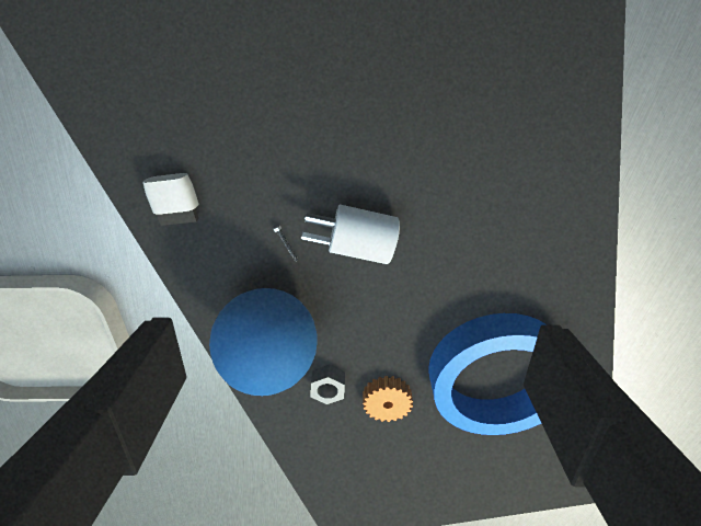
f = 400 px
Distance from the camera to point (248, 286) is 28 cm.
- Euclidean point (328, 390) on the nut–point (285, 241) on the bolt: 13.6 cm
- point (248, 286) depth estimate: 28 cm
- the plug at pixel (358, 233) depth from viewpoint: 23 cm
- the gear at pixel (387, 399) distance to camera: 31.8 cm
